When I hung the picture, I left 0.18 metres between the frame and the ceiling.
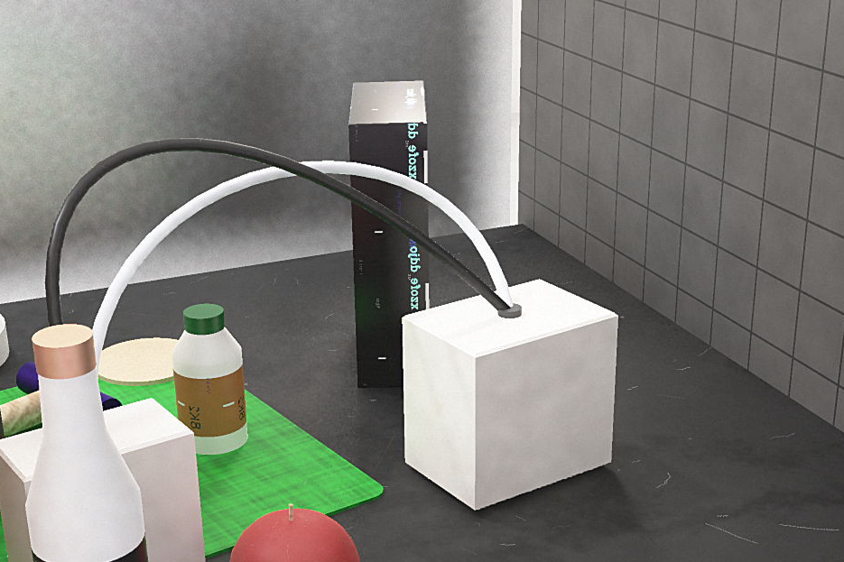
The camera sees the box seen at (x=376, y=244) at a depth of 1.139 metres.
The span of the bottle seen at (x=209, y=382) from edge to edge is 0.051 metres.
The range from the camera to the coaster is 1.243 metres.
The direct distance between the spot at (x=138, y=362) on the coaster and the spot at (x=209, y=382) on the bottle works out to 0.197 metres.
